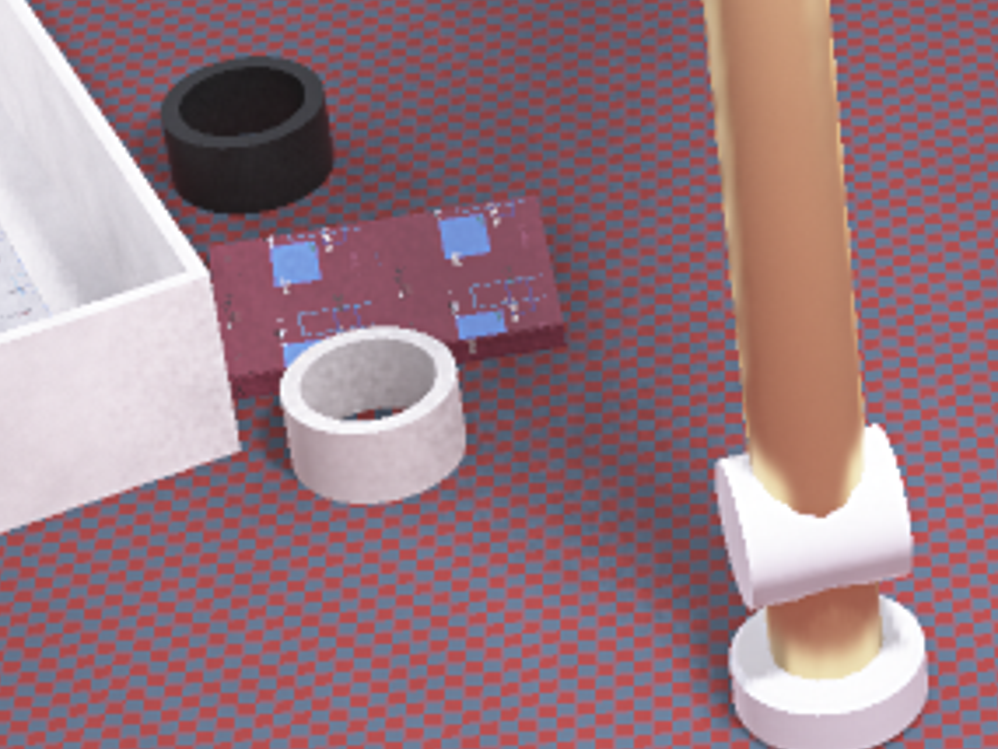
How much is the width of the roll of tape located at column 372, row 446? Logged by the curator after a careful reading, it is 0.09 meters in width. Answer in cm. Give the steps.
Real size = 9.0 cm, as given
So the width is 9.0 cm.
